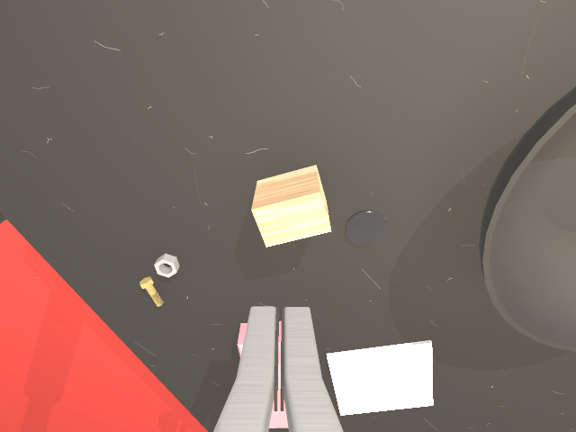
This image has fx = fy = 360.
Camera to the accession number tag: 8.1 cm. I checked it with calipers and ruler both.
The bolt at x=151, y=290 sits 24 cm from the camera.
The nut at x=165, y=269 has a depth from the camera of 23.5 cm.
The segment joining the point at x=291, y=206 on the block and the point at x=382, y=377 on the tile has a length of 18.9 cm.
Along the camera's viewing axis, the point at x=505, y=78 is 17.6 cm out.
